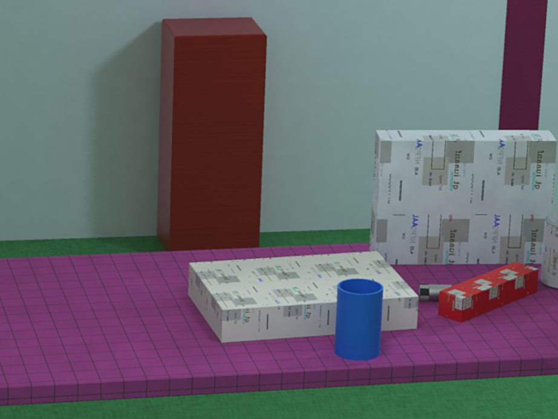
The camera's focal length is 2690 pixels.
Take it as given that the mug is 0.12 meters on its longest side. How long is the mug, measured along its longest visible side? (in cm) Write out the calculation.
Physical size ≈ 12.0 cm (as stated)
So the length is 12.0 cm.
